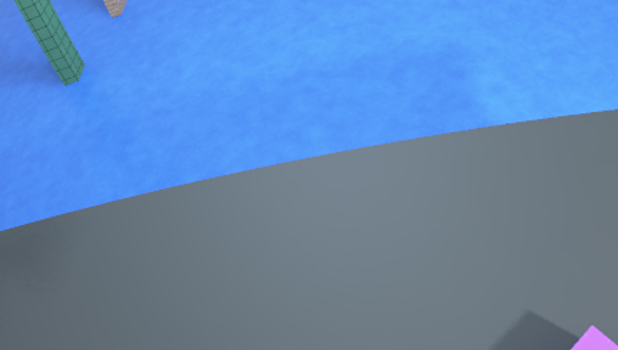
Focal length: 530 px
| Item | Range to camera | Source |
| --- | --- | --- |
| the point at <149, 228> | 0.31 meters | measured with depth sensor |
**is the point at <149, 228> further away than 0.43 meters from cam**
Nope.

